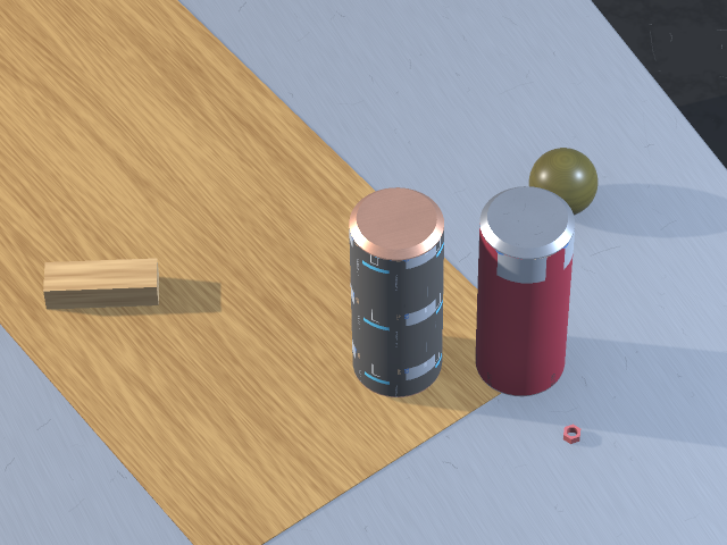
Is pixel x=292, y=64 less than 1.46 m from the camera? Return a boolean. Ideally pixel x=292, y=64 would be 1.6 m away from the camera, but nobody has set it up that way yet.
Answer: False.
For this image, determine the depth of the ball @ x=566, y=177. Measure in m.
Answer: Roughly 1.62 m.
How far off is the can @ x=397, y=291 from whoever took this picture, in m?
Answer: Somewhere near 1.48 m.
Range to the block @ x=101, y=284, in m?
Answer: Its depth is about 1.59 m.
